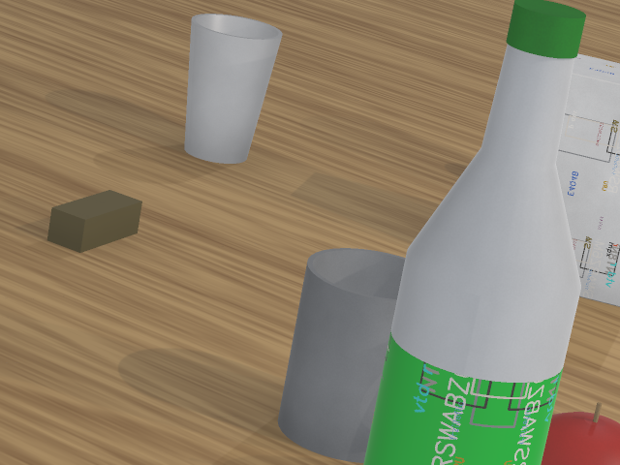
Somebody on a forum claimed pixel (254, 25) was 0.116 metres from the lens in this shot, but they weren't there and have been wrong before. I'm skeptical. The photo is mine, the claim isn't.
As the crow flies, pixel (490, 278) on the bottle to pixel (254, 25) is 0.806 metres.
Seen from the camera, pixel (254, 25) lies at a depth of 1.623 metres.
